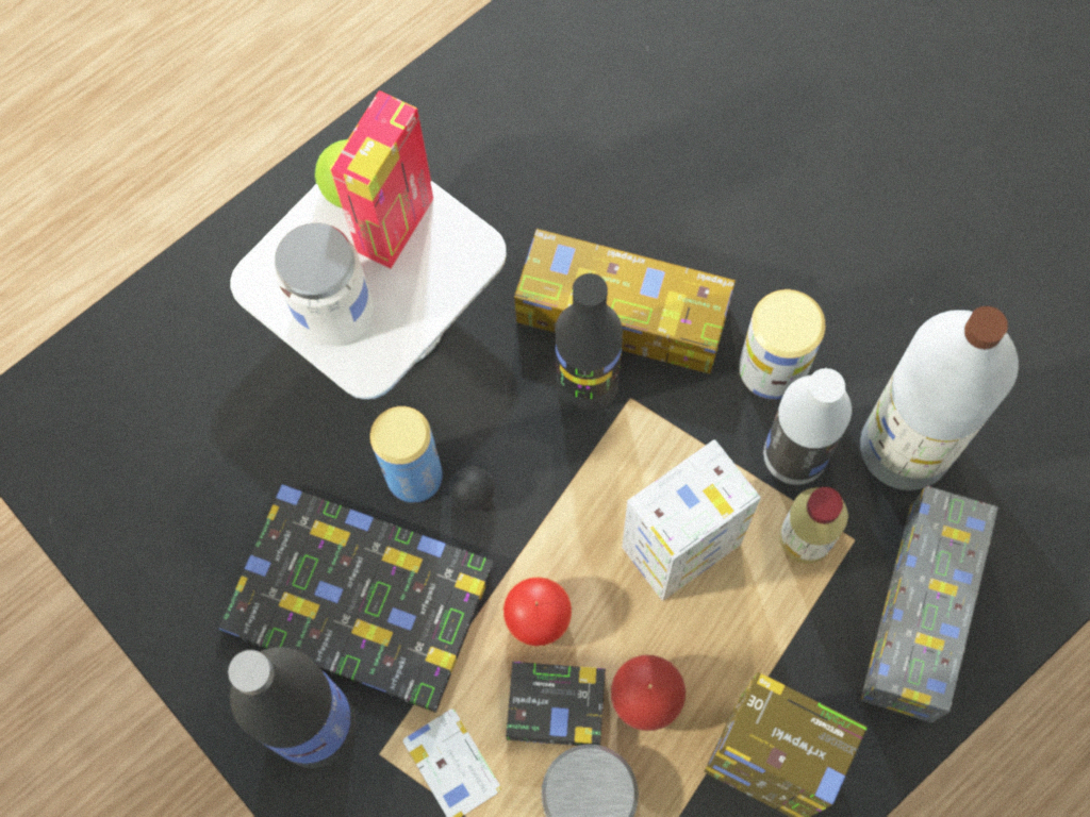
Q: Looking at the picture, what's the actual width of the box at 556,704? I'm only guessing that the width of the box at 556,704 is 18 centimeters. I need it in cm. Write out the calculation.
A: Depth: about 138.7 cm
Edge pixels: (509, 700), (602, 707)
Size in pixels = sqrt((602 - 509)^2 + (707 - 700)^2) = 93 px
Focal length: about 1550 px
True size = depth * size in pixels / focal length = 138.7 * 93 / 1550 = 8.3 cm
